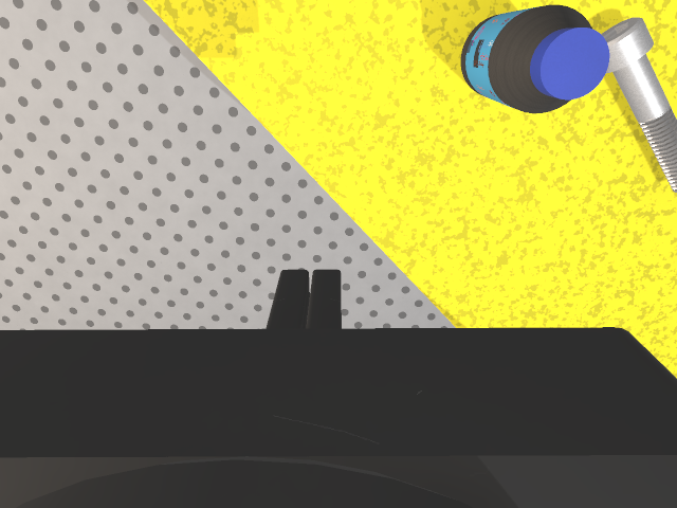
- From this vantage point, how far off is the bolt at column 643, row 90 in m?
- 0.288m.
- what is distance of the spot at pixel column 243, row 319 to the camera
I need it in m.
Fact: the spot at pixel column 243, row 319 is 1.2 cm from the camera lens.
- About 1.227m, going by the photo. Is 1.2 cm a typo?
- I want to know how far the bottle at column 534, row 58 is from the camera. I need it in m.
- 0.21m.
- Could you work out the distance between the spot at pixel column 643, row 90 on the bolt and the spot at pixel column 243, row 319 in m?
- 1.078m.
